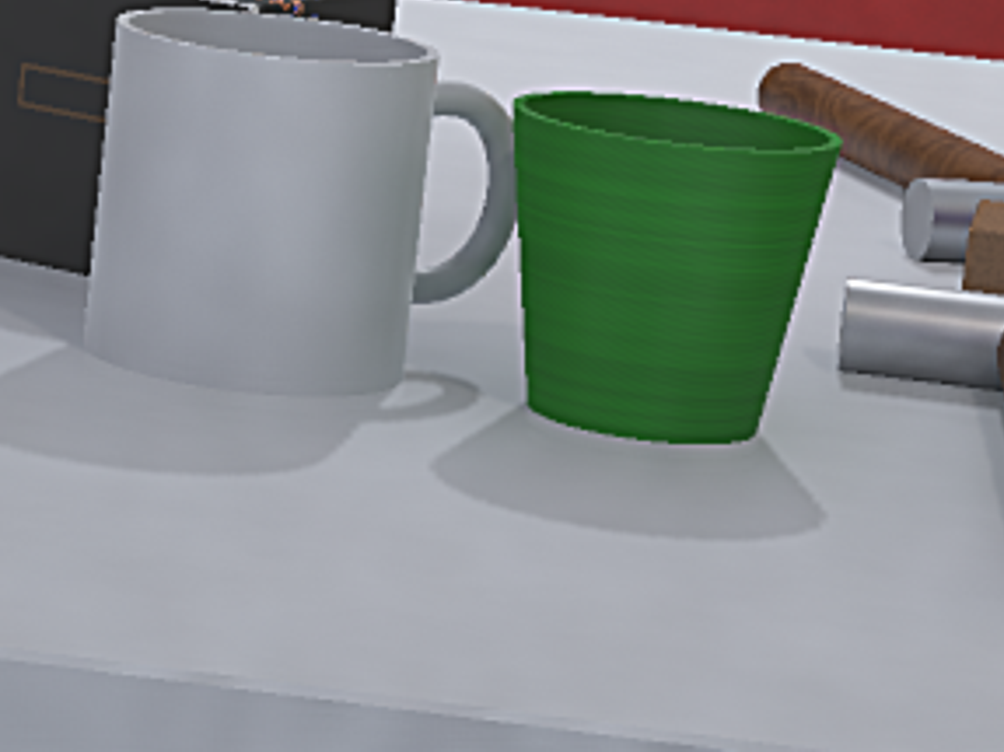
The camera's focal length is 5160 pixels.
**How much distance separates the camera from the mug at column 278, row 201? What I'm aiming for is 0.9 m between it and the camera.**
1.35 m

